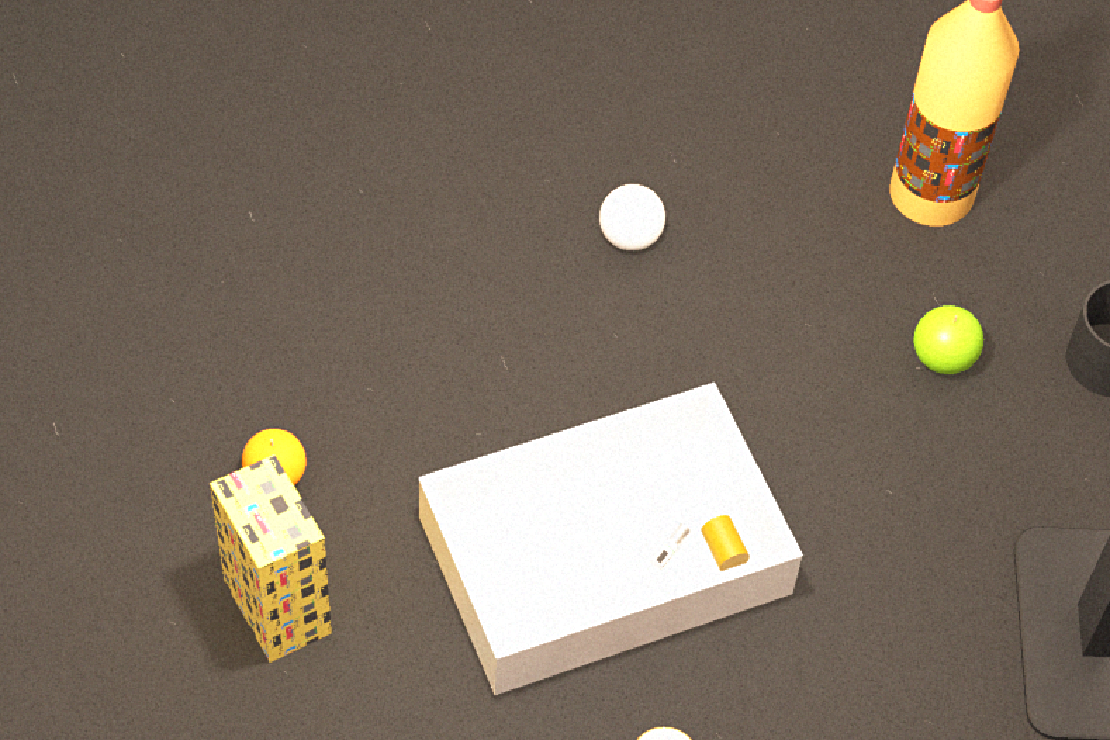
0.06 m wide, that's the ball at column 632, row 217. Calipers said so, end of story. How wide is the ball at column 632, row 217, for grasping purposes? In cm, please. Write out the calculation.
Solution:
Actual size ≈ 6.0 cm (as stated)
So the width is 6.0 cm.
